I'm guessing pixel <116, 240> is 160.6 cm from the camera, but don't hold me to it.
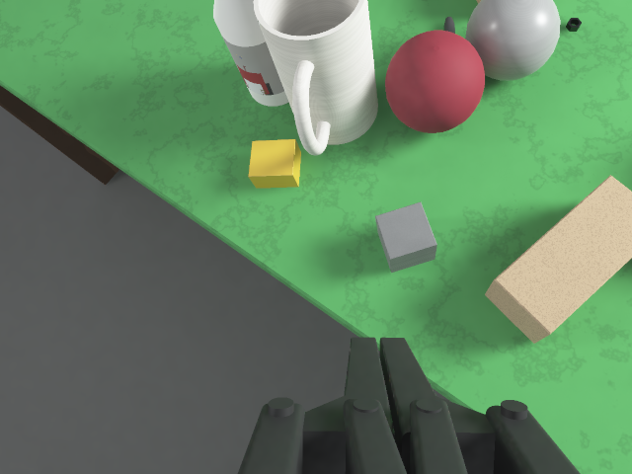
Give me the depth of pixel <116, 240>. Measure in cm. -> 117.1 cm
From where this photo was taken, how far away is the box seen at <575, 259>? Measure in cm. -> 27.7 cm
